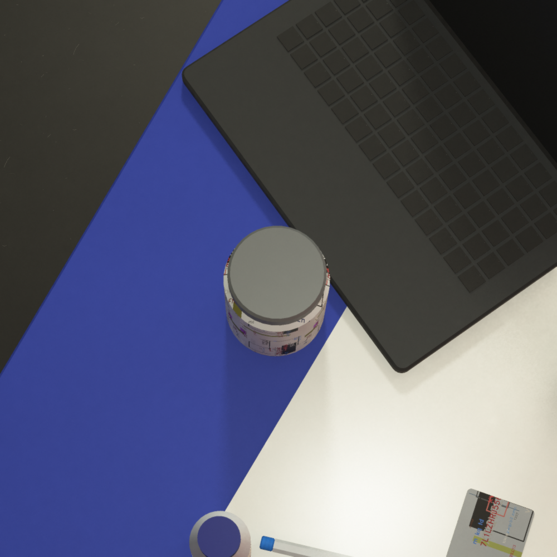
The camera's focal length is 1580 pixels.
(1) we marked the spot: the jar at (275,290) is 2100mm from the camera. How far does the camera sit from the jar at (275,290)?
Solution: 2100mm
